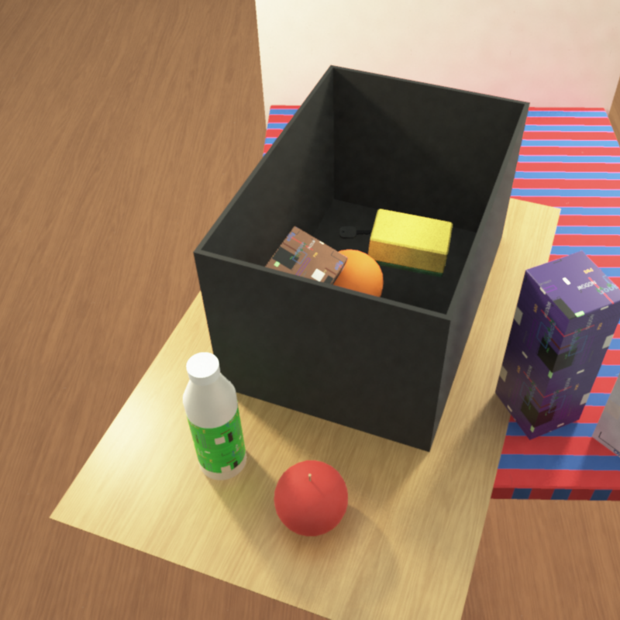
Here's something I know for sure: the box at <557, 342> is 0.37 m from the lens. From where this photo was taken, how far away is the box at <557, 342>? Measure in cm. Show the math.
Depth = 37.0 cm (your figure)
Answer: 37.0 cm
